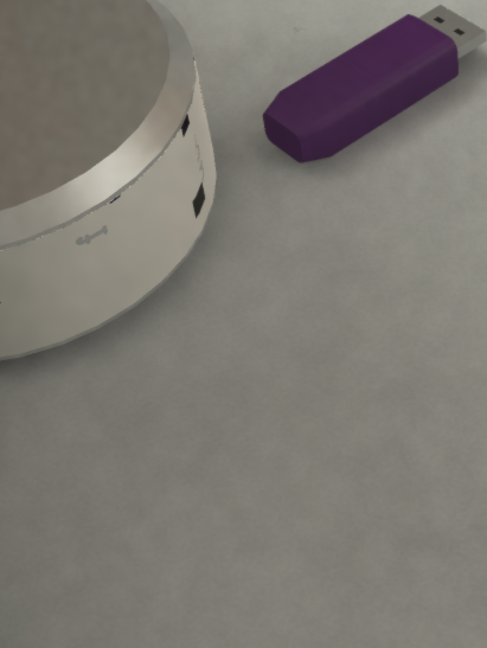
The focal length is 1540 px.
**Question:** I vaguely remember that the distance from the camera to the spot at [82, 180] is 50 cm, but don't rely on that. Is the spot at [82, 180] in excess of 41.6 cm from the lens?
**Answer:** No

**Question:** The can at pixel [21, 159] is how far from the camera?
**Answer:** About 26.8 cm

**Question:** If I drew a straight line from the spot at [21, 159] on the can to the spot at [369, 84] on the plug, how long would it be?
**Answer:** About 7.7 cm

